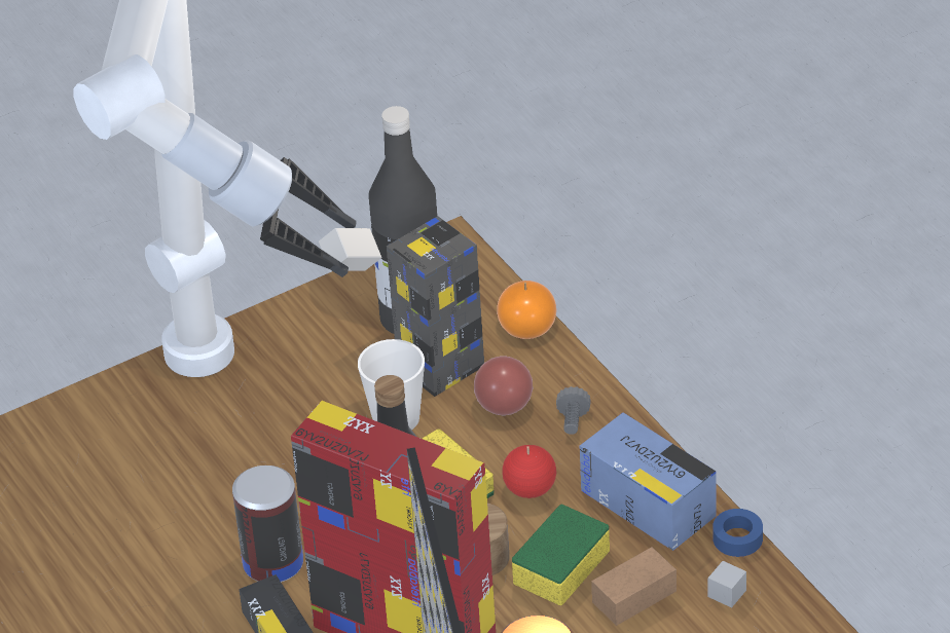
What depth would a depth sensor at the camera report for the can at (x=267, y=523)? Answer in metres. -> 3.58m.
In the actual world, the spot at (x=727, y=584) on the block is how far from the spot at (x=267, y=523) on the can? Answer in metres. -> 0.49m.
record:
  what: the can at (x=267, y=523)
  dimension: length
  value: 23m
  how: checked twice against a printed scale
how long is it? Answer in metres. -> Roughly 0.12m. The 23m figure must have the wrong number or unit.
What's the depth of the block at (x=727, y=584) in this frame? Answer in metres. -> 3.58m.
